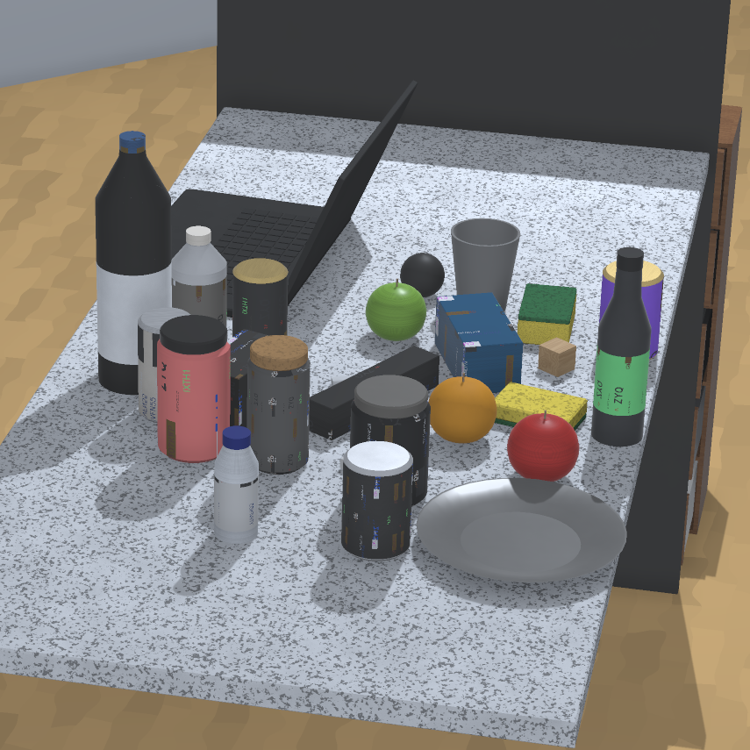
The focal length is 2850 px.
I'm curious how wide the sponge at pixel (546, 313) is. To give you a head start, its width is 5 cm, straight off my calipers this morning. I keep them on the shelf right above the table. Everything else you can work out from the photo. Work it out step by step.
Physical span ≈ 5.0 cm, as given
So the width is 5.0 cm.
